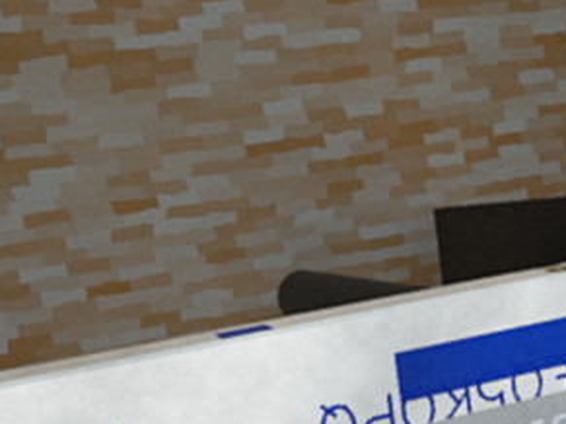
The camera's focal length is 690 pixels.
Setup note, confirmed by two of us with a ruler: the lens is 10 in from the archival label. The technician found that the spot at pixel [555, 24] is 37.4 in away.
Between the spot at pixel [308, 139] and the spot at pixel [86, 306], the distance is 13 in.
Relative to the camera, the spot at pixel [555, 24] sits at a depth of 37.4 in.
